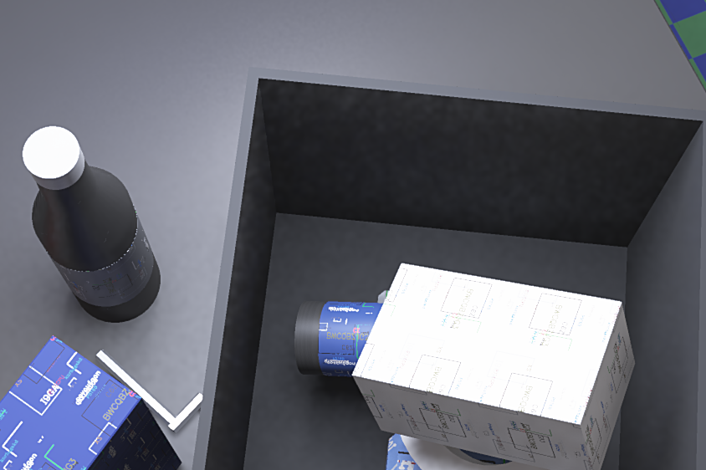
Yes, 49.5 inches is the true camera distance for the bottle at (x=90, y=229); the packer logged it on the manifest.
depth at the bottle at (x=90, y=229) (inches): 49.5
